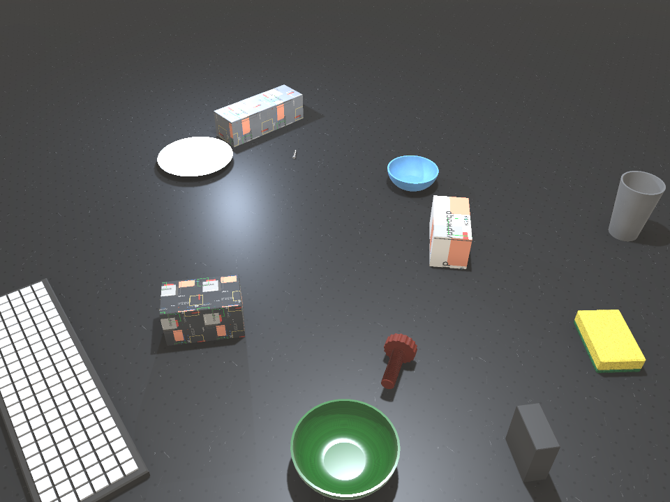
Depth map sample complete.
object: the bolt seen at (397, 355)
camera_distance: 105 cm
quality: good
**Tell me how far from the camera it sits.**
Depth: 105 cm.

